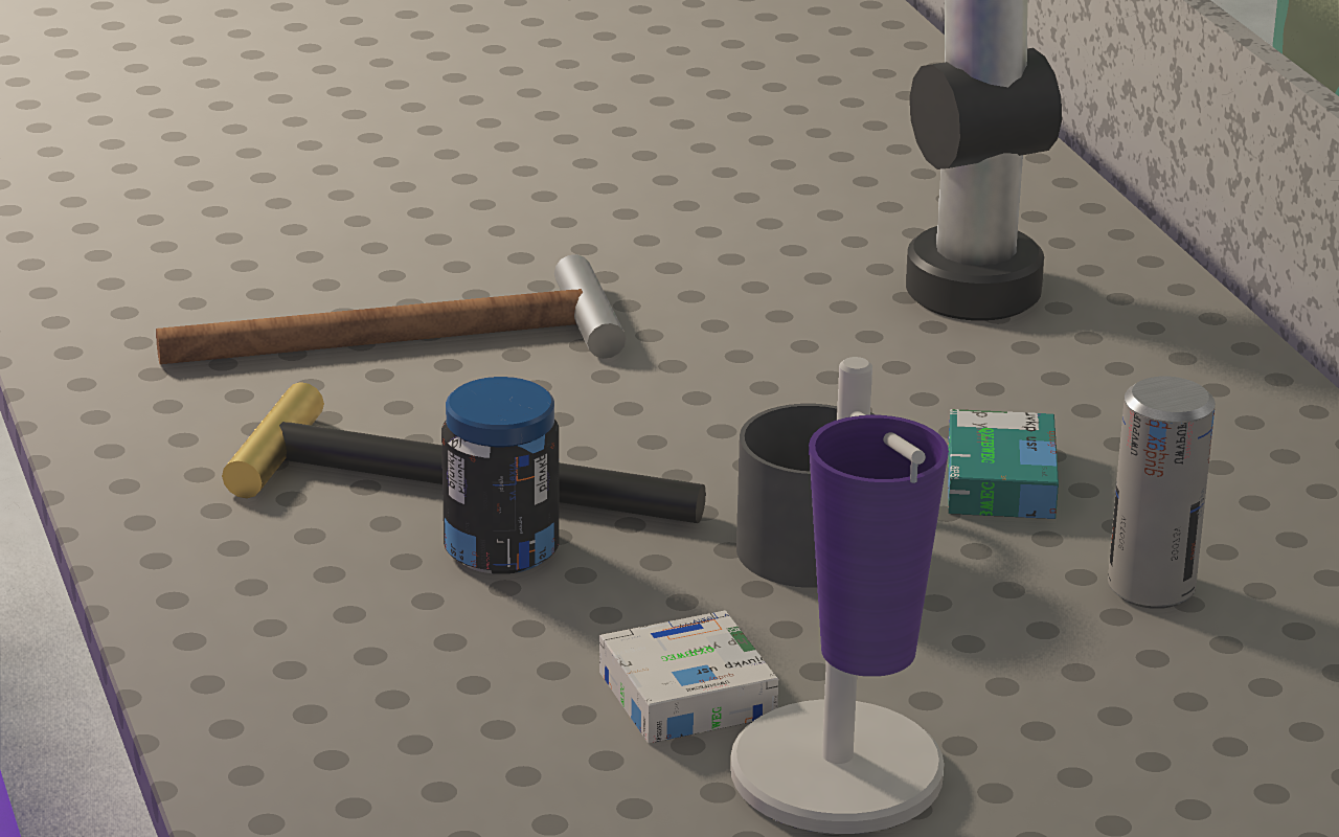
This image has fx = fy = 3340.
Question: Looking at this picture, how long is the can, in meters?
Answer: 0.14

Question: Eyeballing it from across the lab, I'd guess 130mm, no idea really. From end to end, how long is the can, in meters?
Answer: 0.14

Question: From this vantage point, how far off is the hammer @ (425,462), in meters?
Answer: 2.11

